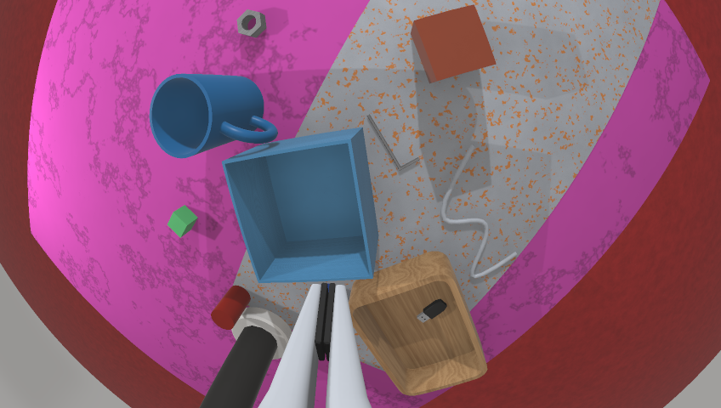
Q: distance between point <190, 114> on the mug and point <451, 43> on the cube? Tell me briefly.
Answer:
Roughly 9.7 in.
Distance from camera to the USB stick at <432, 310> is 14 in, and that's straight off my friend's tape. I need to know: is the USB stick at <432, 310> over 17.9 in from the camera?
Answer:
Nope
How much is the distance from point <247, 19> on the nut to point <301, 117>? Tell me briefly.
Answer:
Straight line: 5 in.
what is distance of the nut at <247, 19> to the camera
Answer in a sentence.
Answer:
The depth is 10.3 in.
